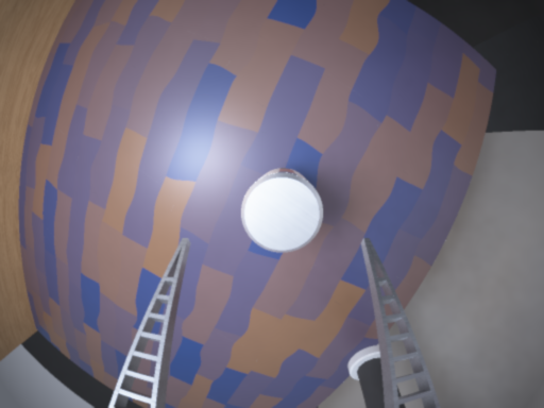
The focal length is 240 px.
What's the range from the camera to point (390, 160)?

Depth: 29.7 centimetres.

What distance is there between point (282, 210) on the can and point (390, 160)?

About 19.2 centimetres, straight-line.

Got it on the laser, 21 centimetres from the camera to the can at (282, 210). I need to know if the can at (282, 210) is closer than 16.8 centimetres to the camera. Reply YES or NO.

NO.

